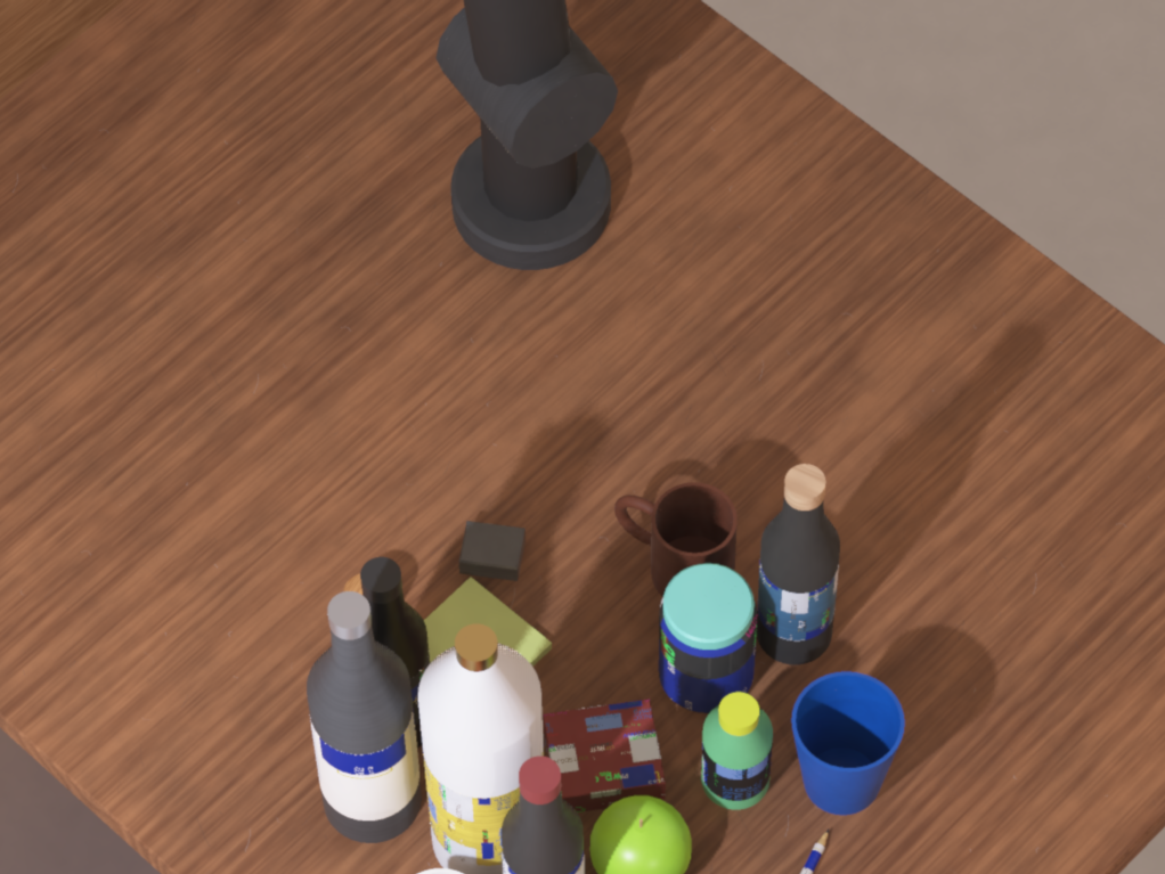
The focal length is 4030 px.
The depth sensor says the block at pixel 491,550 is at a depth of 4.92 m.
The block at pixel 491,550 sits 4.92 m from the camera.
